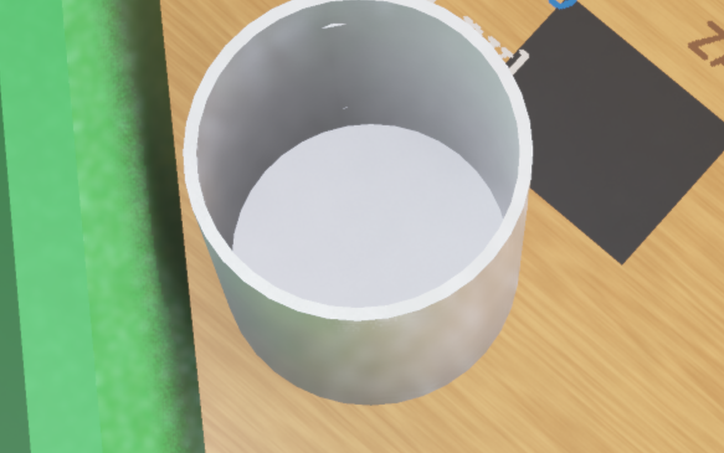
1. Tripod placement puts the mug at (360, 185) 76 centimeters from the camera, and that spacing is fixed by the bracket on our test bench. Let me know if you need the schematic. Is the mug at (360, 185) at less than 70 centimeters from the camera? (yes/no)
No
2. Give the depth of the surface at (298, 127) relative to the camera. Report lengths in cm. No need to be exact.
75
